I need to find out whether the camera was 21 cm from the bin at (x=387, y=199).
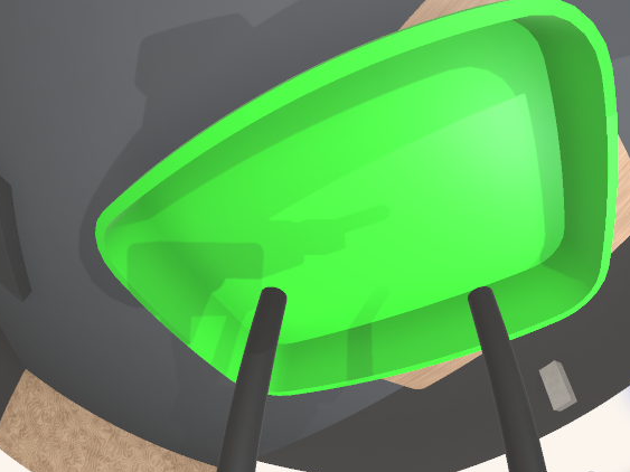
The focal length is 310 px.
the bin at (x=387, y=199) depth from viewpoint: 19 cm
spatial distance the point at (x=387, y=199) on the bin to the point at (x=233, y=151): 10 cm
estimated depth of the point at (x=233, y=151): 18.3 cm
